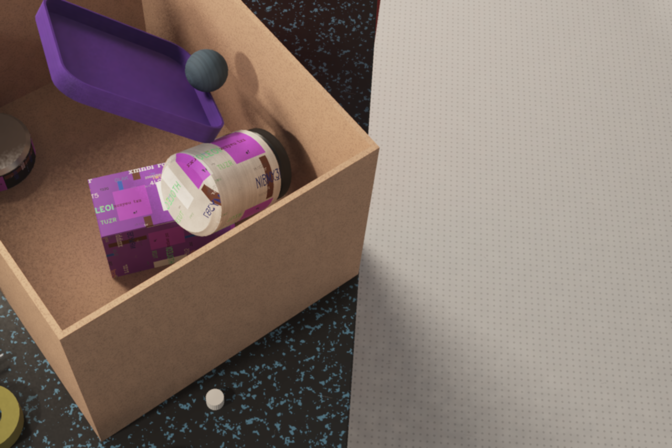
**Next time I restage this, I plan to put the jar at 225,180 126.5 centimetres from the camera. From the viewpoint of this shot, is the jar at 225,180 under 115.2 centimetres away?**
yes

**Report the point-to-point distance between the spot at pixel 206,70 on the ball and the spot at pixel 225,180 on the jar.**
around 11.1 centimetres

